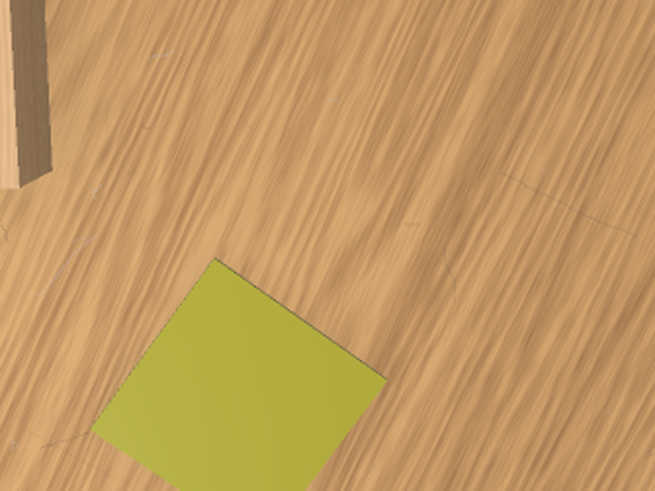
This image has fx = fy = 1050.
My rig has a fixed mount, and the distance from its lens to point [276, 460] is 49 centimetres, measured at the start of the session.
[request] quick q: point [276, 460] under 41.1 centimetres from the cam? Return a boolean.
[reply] False
